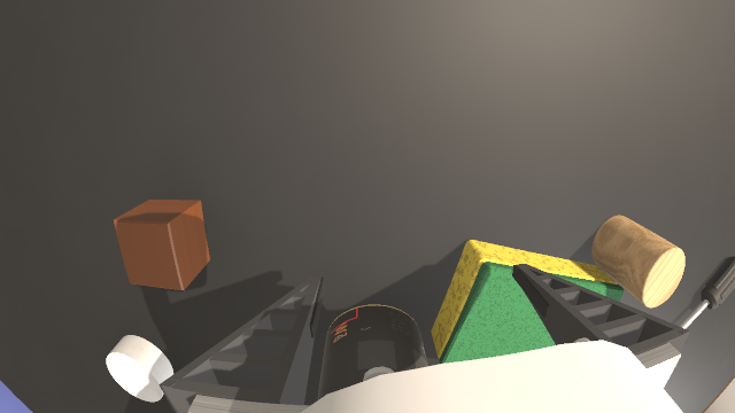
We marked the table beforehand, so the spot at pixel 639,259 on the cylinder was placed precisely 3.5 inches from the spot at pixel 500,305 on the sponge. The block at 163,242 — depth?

5.7 inches

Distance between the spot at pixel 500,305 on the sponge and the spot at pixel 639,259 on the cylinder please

3.5 inches

